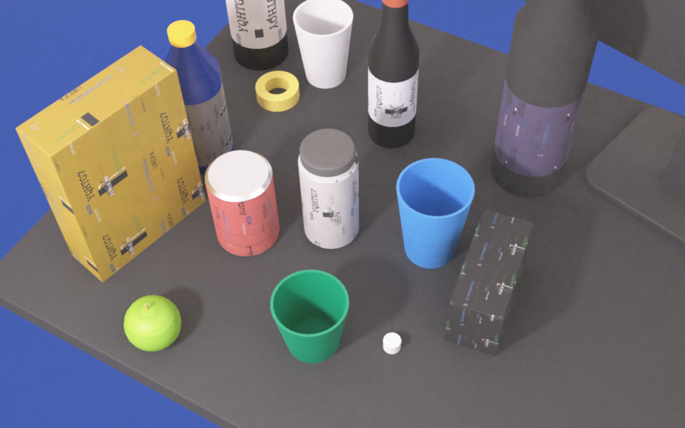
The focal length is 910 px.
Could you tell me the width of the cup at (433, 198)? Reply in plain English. That'd be about 0.076m.
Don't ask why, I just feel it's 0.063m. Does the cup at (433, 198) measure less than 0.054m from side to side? No.
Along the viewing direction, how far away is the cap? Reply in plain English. The depth is 0.975m.
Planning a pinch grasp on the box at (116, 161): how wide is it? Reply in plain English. That'd be about 0.174m.
